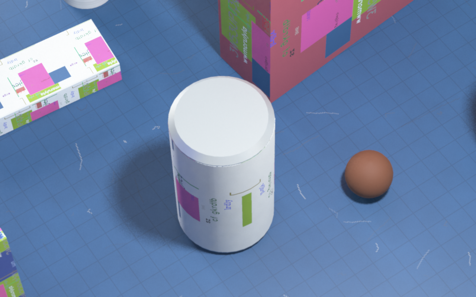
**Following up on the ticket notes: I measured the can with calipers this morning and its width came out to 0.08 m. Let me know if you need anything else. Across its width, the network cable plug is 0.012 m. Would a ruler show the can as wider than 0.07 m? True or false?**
true

